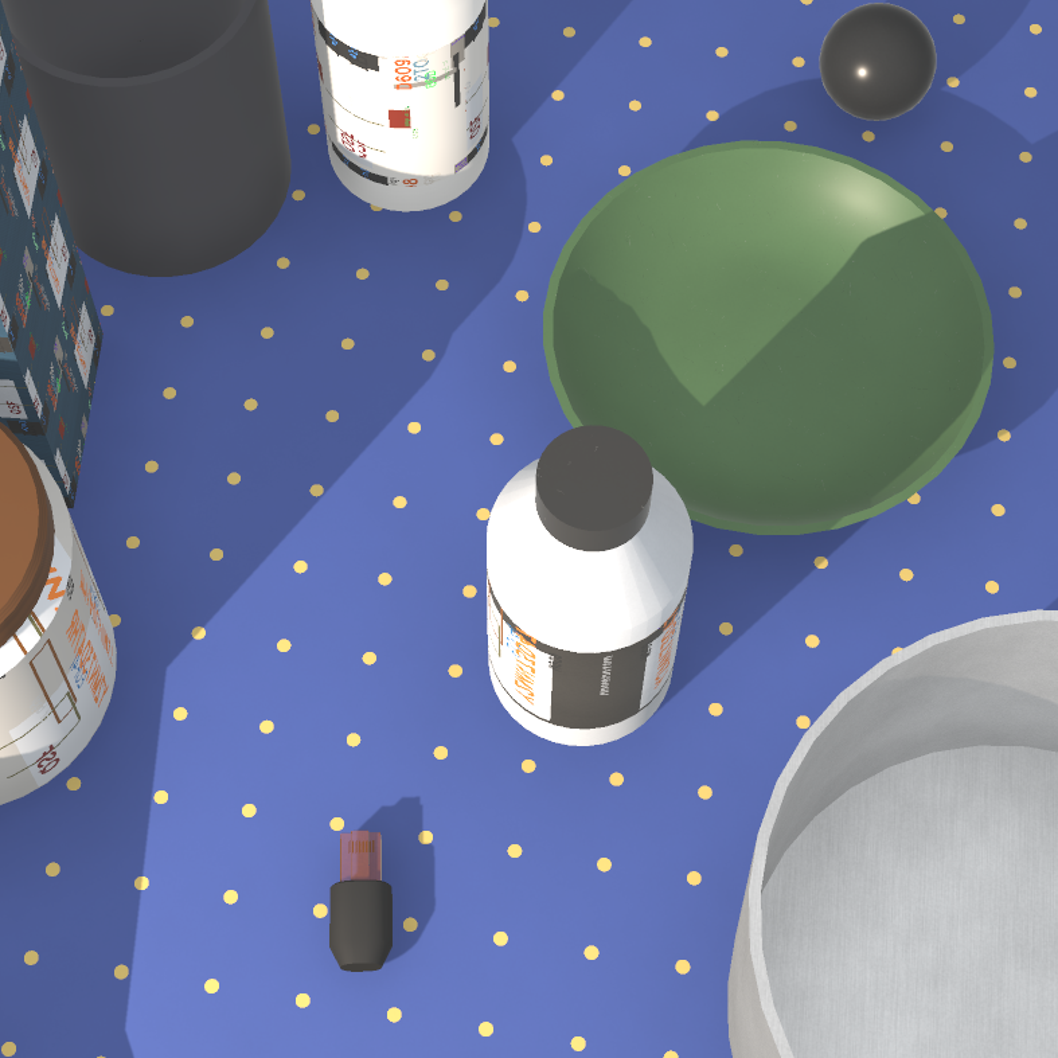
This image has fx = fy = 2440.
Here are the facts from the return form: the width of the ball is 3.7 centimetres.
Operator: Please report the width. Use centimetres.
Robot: 3.7 centimetres
